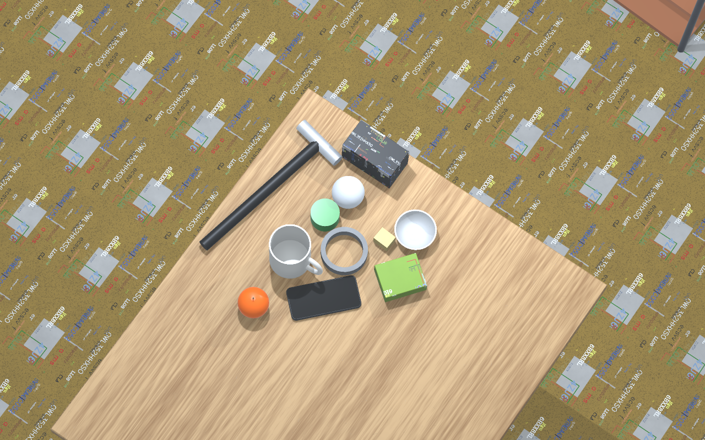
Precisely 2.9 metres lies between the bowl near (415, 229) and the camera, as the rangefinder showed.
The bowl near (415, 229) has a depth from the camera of 2.9 metres.
